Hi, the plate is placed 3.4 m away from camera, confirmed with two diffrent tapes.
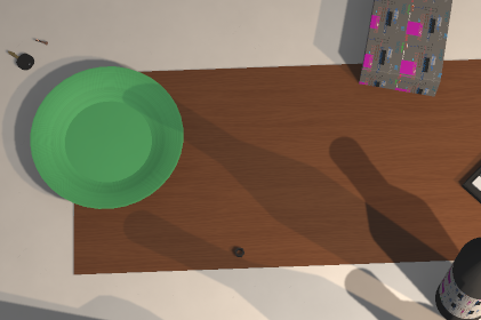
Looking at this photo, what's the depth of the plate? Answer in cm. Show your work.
Depth ≈ 340.0 cm, as given
So the depth is 340.0 cm.
